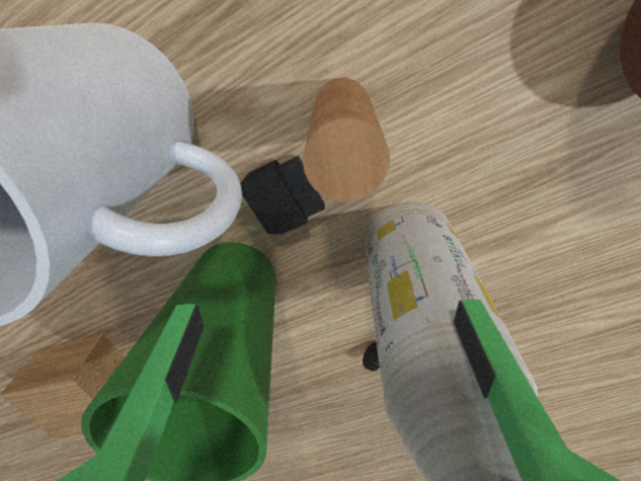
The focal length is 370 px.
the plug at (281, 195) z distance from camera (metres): 0.189
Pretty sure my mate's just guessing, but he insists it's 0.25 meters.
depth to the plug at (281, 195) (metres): 0.189
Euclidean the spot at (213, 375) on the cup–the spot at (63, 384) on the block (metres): 0.169
